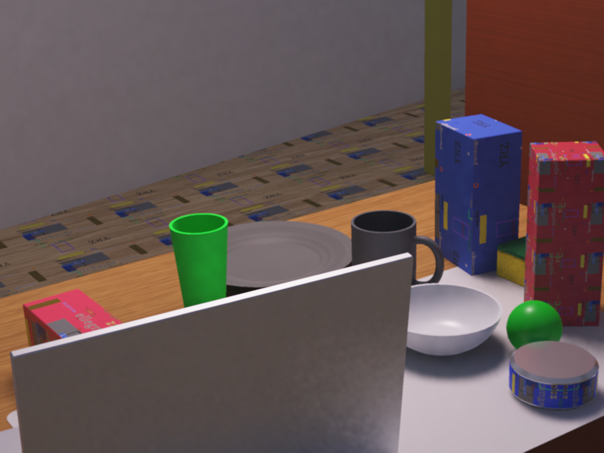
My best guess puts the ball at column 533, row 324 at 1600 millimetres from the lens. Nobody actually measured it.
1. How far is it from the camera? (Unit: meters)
1.092 meters
